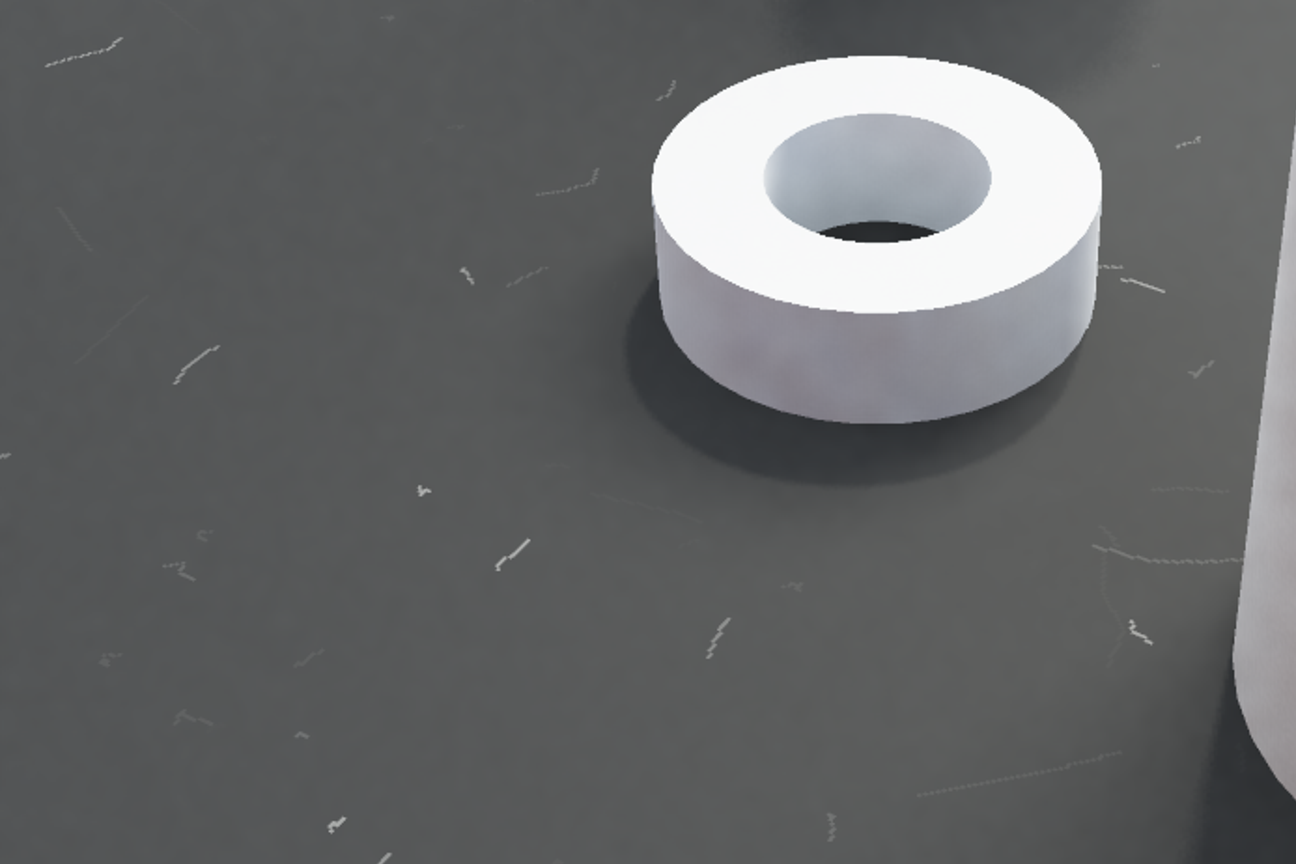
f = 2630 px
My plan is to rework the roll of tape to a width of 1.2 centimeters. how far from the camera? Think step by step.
Real span: about 6.0 cm
Edges: (656, 239), (1097, 239)
Span in pixels = 1097 - 656 = 441 px
Distance = focal length * real span / span in pixels = 2630 * 6.0 / 441 = 35.8 cm
